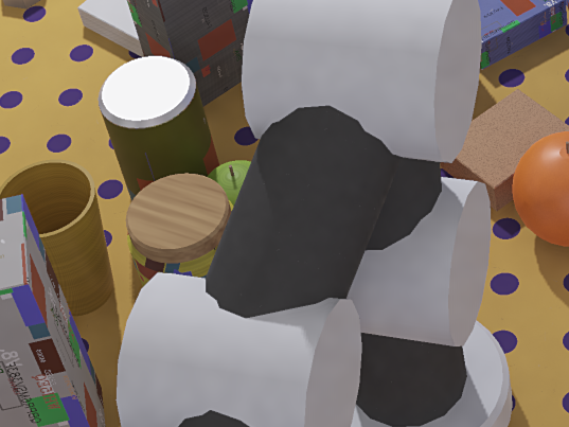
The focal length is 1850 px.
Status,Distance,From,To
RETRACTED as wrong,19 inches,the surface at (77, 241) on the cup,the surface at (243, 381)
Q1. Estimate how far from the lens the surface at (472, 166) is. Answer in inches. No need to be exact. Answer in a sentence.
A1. It's 54 inches away.

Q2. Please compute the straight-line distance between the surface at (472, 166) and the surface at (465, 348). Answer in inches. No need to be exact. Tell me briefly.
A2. Approximately 7 inches.

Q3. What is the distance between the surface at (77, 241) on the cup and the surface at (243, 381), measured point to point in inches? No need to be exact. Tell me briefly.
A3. Around 13 inches.

